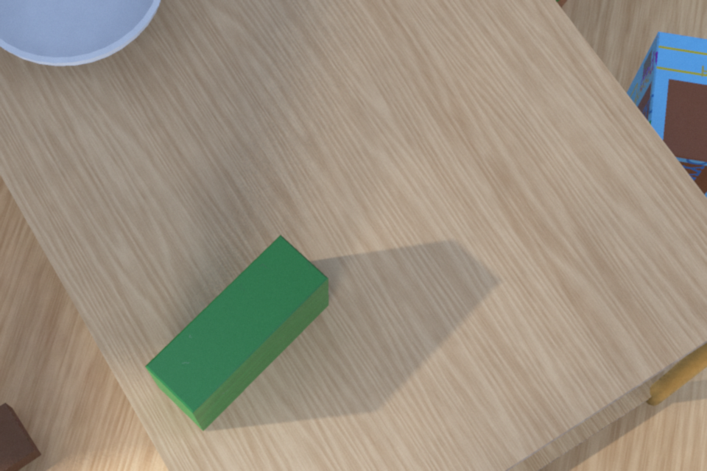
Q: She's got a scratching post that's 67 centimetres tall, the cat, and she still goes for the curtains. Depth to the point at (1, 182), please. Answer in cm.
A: about 81 centimetres
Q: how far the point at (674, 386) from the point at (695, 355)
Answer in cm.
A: about 6 centimetres
